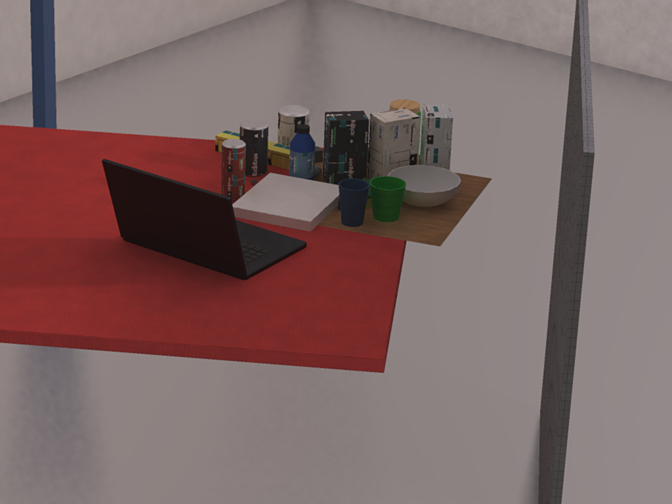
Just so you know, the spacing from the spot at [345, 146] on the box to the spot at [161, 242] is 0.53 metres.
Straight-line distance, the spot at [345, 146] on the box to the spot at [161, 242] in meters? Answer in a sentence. It's 0.53 metres.
